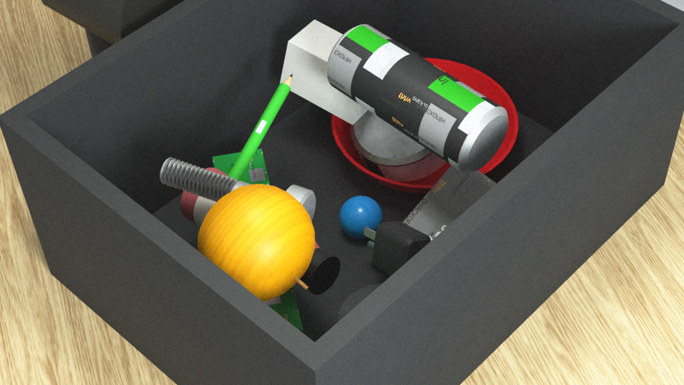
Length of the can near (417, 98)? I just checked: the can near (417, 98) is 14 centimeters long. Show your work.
True span = 14.0 cm (your figure)
There's nothing to calculate: the length is 14.0 cm.
